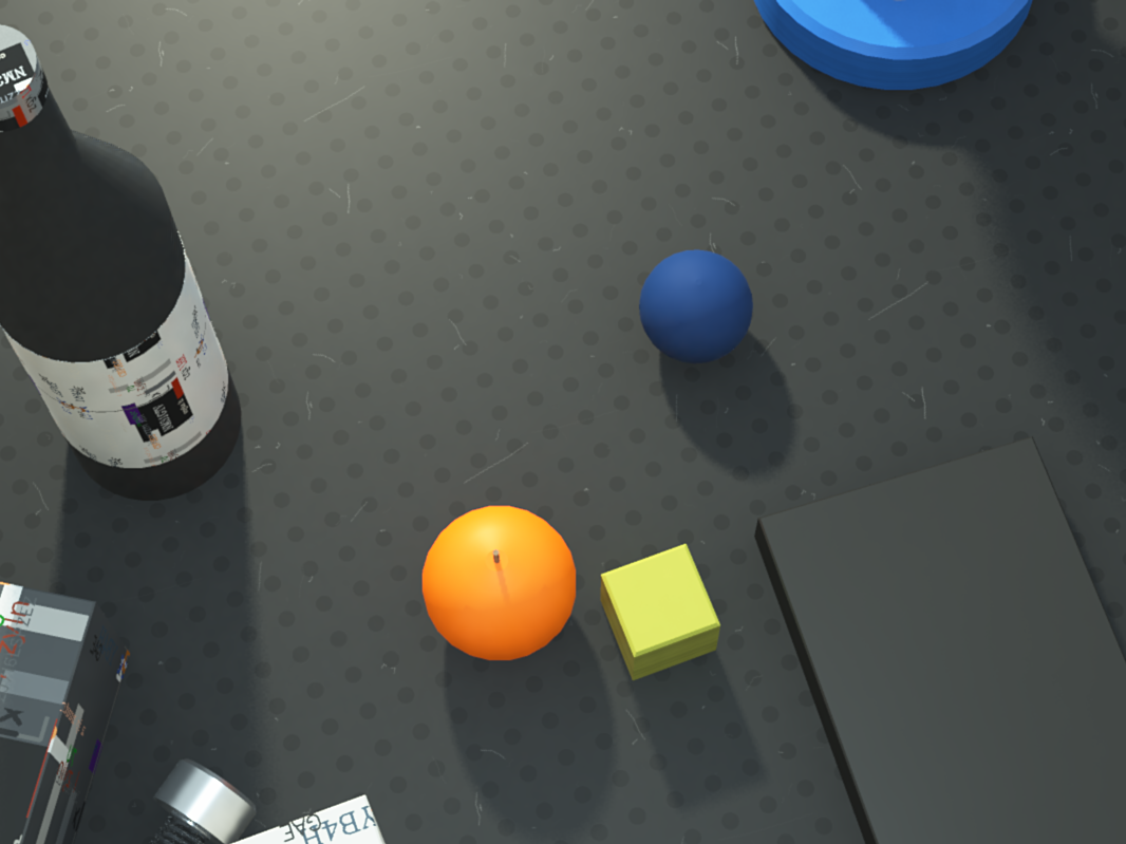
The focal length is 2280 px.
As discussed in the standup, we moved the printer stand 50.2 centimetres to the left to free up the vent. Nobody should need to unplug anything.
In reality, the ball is 4.9 centimetres wide.
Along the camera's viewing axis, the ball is 97.6 centimetres out.
